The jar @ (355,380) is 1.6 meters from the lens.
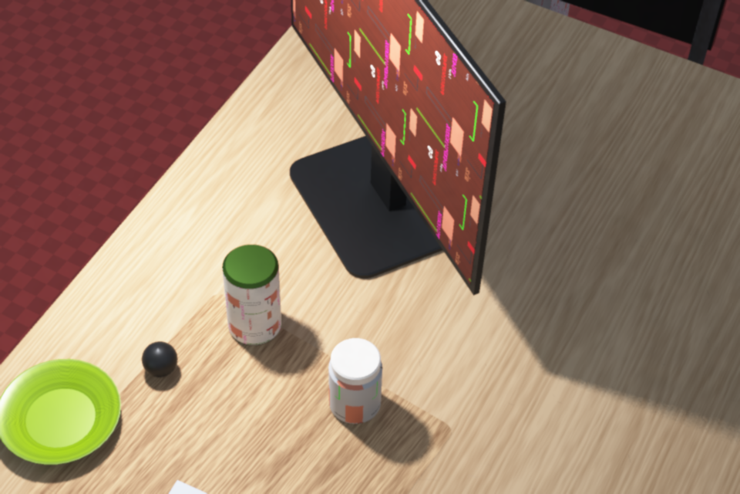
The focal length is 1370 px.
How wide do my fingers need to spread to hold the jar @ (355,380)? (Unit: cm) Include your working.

Distance ≈ 160.0 cm (from the question)
Edges: (329, 380), (381, 380)
Apparent size = 381 − 329 = 52 px
Actual size = distance × apparent size ÷ focal length = 160.0 × 52 ÷ 1370 = 6.1 cm
